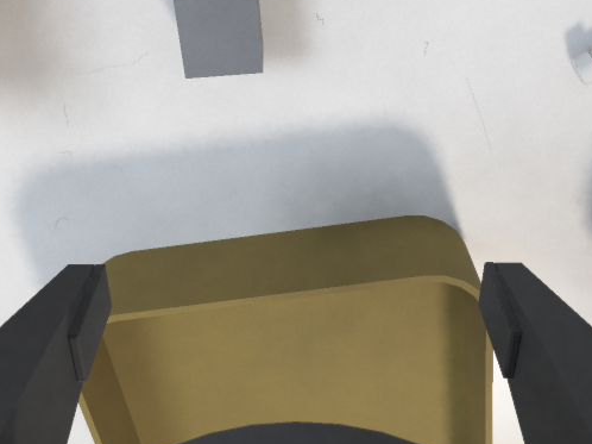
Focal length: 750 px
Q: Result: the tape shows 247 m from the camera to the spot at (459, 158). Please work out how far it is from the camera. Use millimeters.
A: About 247 millimetres, going by the photo. Is 247 m a typo?
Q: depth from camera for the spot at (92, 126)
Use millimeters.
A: Close to 237 millimetres.
